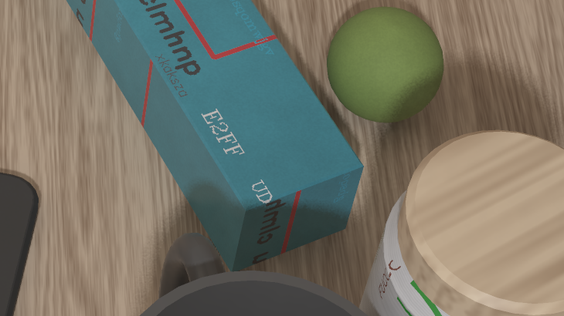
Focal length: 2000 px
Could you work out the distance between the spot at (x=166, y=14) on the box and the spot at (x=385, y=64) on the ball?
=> It's about 7.5cm.
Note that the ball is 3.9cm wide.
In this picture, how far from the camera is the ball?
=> The camera is 66.5cm from the ball.
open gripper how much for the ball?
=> 3.9cm
